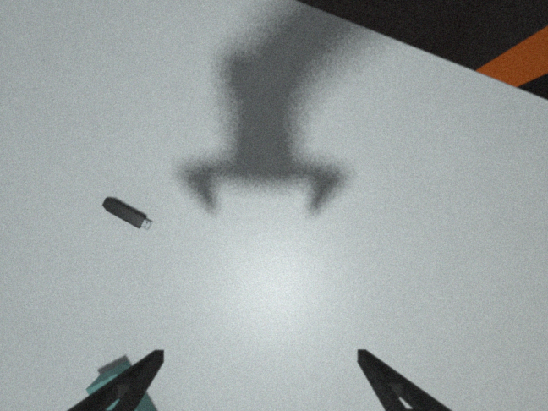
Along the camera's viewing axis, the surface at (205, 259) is 11 inches out.
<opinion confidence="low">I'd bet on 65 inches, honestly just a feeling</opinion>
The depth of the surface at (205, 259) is 11 inches.
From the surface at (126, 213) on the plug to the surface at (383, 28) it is 28 inches.
